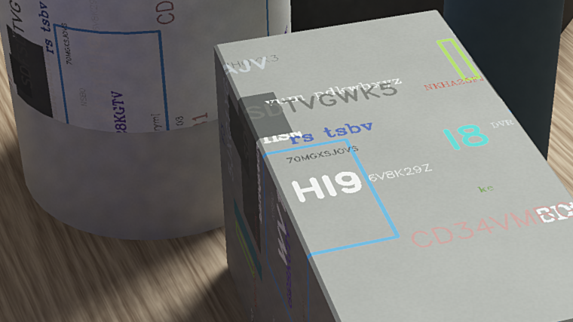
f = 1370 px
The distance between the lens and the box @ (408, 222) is 30 cm.
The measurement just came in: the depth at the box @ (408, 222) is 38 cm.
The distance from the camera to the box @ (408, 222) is 38 cm.
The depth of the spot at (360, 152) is 40.7 cm.
